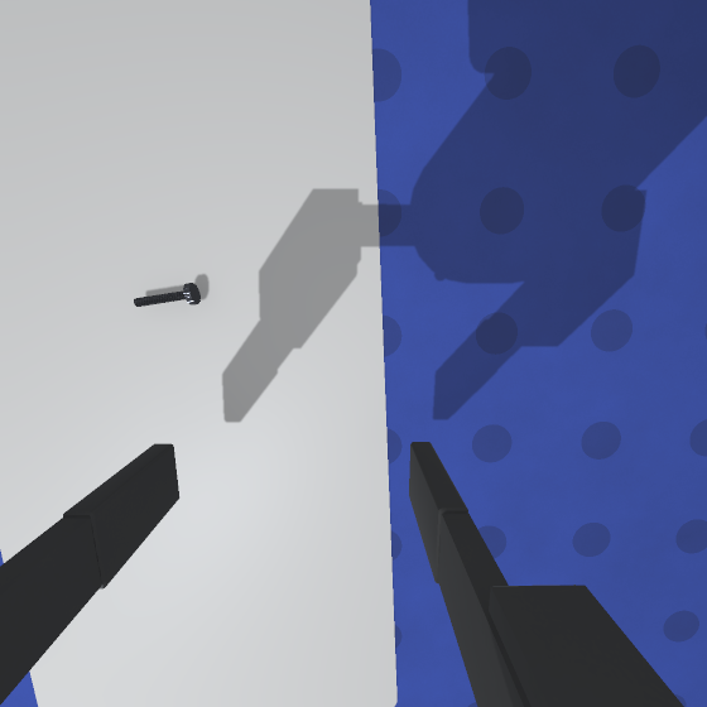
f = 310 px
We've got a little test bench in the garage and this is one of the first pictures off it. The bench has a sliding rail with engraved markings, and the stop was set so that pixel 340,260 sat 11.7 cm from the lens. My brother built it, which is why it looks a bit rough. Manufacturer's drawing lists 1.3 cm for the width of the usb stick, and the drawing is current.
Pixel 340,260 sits 11.7 cm from the camera.
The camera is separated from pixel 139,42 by 10.6 cm.
